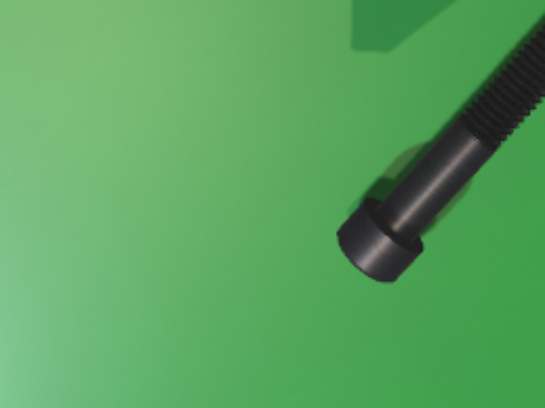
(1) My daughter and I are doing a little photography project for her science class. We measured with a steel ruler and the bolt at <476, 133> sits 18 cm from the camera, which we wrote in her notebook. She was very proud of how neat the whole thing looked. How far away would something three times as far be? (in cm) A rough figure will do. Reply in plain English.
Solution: It works out to 54 cm.
